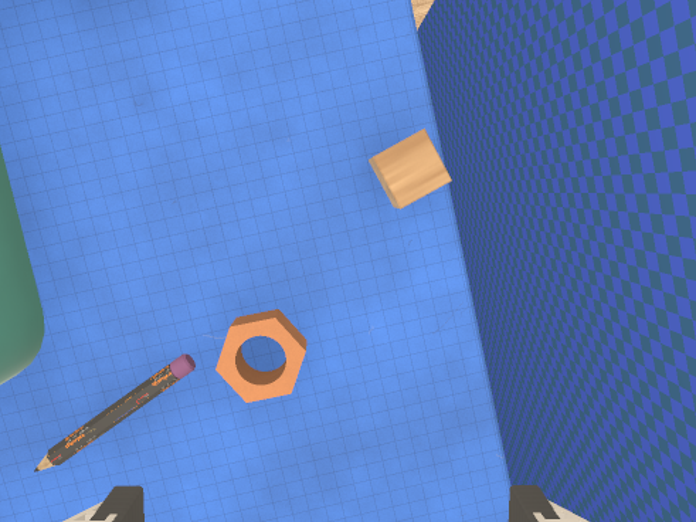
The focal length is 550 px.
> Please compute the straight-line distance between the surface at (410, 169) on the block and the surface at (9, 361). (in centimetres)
20 cm
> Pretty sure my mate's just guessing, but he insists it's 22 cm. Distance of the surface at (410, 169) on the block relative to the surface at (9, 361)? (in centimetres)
20 cm
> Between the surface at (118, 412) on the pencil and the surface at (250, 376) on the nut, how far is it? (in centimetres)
7 cm
